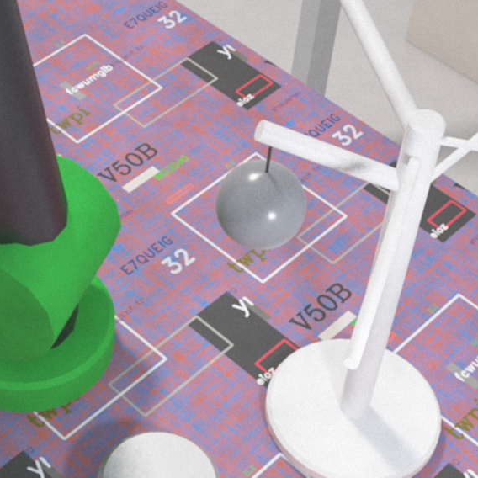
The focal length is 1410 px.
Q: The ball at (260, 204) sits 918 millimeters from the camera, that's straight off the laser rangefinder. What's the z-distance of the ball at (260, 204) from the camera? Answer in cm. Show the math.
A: Depth ≈ 91.8 cm (from the question)
So the depth is 91.8 cm.
